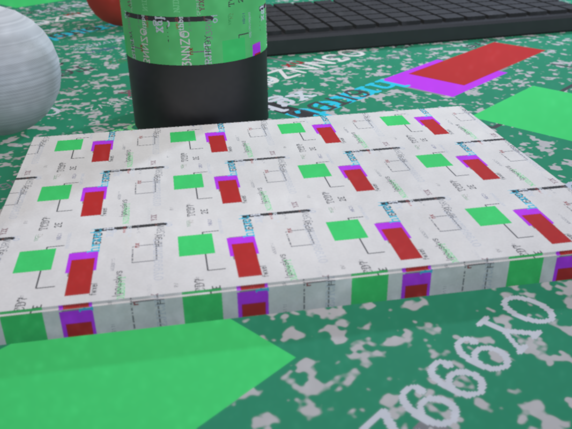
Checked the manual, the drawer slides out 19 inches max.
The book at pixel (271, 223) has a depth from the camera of 9.6 inches.
